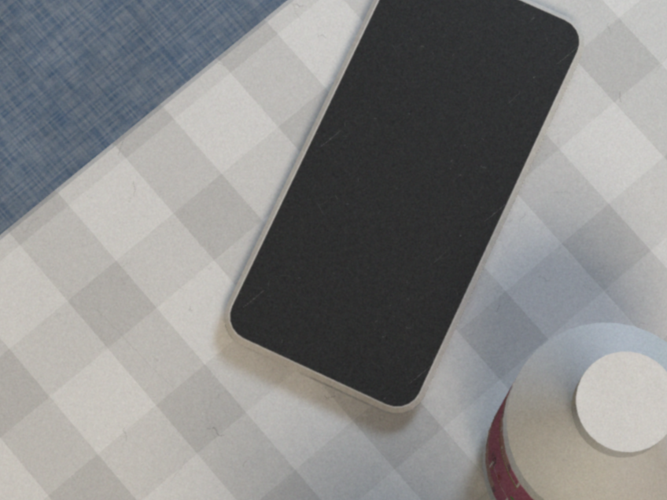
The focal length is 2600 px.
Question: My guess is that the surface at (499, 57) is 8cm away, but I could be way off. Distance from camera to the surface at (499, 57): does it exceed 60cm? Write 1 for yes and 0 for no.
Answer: 1

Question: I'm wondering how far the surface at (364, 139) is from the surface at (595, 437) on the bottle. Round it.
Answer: about 20cm

